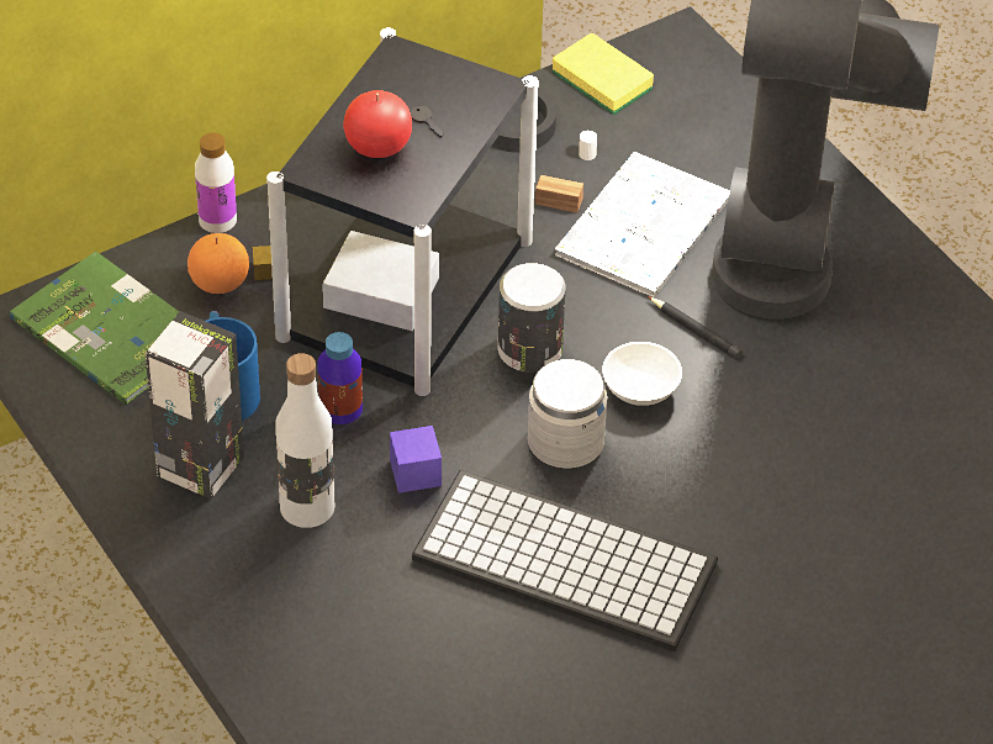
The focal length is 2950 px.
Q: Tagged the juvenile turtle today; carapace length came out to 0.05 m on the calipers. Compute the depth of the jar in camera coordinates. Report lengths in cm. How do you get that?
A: Real span ≈ 8.3 cm
Edges: (528, 413), (605, 413)
Span in pixels = 605 − 528 = 77 px
Depth = focal length × real span / span in pixels = 2950 × 8.3 / 77 = 318.0 cm
